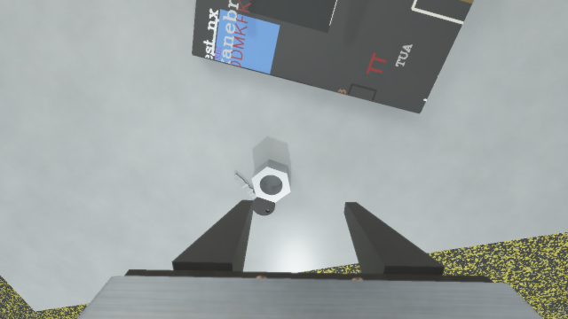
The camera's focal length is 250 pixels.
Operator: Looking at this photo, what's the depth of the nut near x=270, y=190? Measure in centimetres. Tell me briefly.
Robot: Maybe 23.5 cm.
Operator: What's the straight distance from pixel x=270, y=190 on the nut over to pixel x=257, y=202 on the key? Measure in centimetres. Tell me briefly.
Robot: Just about 2.3 cm.
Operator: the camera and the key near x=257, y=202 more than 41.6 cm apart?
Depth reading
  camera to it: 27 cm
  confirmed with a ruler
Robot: no
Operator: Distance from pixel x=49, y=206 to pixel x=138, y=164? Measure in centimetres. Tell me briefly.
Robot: 13.4 cm
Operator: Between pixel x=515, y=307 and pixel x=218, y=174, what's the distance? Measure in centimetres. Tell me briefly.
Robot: 23.4 cm
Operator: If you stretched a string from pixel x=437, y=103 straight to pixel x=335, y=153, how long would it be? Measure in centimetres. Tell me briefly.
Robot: I get 10 cm.
